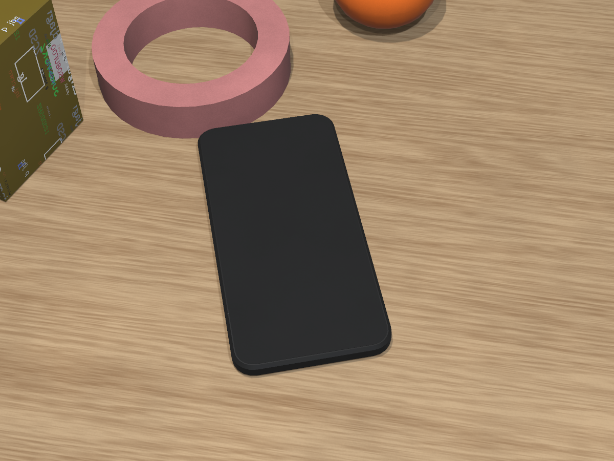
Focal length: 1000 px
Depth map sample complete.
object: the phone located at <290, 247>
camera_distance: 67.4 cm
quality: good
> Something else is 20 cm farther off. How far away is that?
87.4 cm
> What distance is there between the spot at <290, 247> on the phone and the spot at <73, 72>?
25.7 cm
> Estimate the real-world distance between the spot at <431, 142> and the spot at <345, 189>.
8.7 cm
